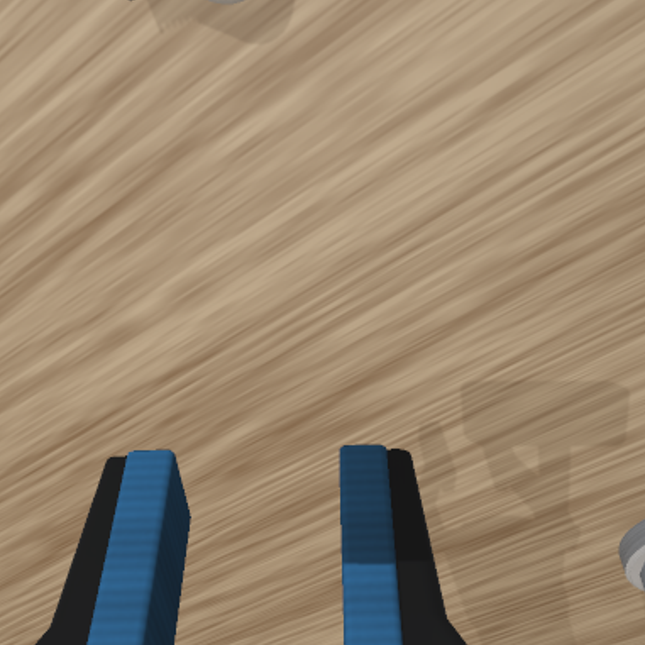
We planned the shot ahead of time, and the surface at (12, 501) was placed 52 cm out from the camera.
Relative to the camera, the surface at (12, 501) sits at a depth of 52 cm.
